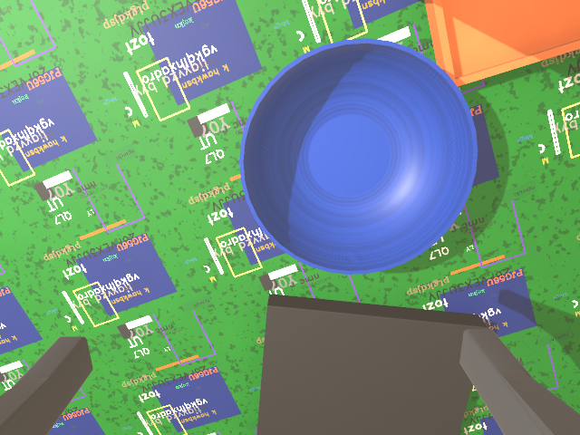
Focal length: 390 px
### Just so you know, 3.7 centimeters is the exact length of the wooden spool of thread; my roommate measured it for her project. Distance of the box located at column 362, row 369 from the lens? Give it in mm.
371

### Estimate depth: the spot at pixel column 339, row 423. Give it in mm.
391

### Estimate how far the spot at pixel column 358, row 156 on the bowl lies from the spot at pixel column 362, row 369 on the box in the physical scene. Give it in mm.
201

